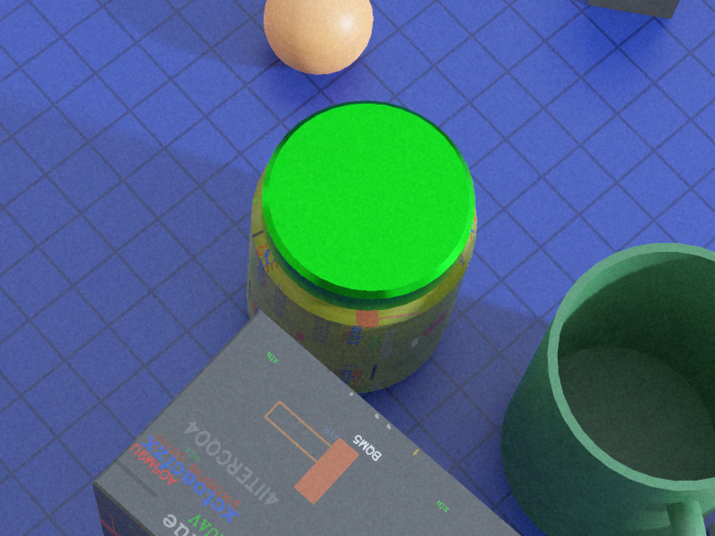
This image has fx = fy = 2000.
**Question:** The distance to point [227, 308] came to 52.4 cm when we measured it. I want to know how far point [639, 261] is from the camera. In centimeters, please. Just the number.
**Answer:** 46.1

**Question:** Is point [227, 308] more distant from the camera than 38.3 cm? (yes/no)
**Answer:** Yes.

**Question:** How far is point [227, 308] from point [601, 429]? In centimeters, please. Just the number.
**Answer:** 10.2

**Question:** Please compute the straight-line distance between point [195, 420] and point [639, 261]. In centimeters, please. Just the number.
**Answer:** 12.7

